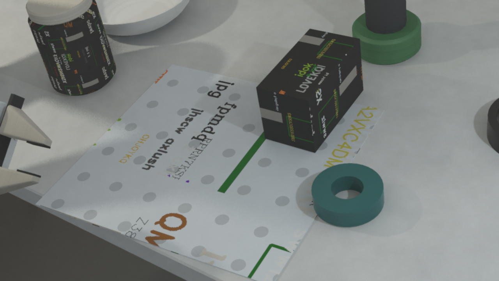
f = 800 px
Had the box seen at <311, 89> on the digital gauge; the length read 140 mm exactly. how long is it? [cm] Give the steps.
True span = 14.0 cm (from the question)
Answer: 14.0 cm
